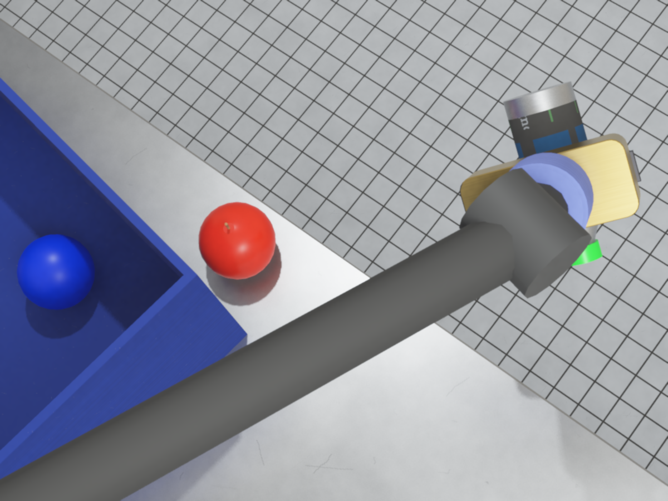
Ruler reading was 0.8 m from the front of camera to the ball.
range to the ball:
0.8 m.
